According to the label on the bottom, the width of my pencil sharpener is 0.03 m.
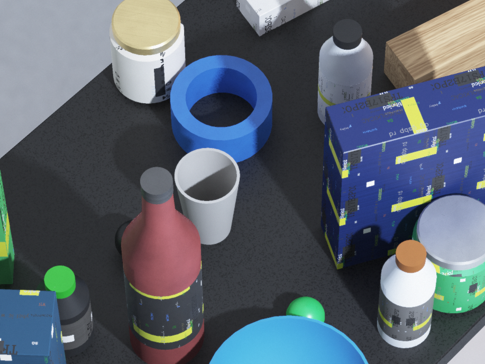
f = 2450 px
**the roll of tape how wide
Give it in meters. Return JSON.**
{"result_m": 0.11}

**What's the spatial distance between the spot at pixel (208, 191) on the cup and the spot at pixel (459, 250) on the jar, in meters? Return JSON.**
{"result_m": 0.29}

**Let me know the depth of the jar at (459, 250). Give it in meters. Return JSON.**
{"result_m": 2.44}

